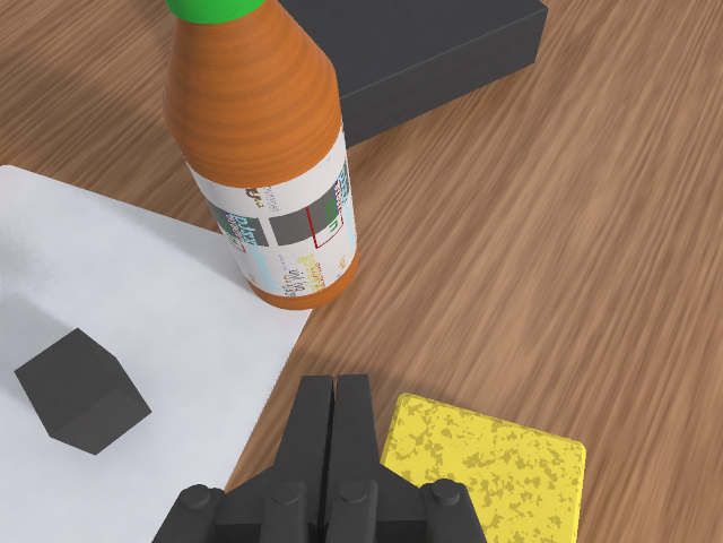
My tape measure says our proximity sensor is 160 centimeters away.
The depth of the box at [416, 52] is 29.6 centimeters.
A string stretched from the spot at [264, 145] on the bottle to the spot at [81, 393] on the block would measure 12.6 centimeters.
